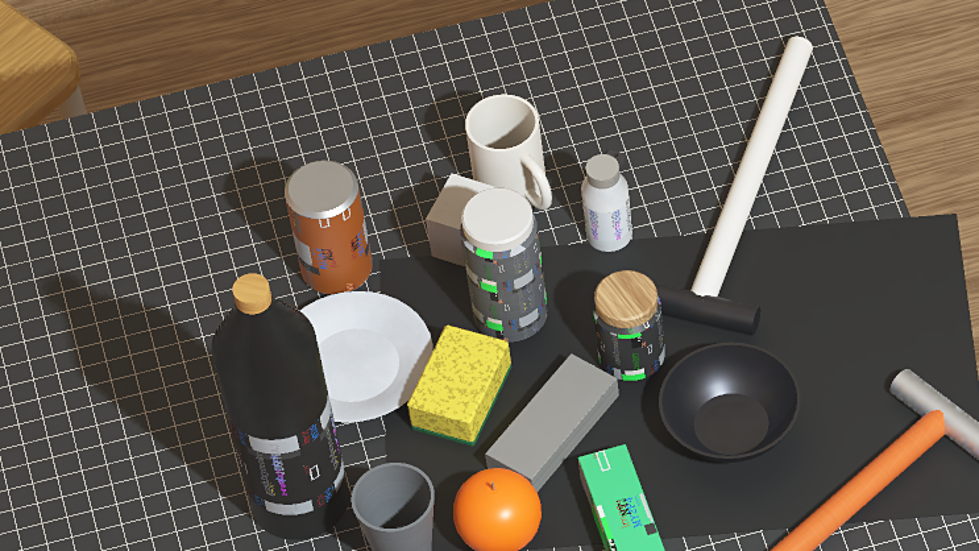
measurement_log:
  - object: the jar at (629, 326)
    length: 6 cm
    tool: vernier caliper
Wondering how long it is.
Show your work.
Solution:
Real size ≈ 6.0 cm (your figure)
So the length is 6.0 cm.
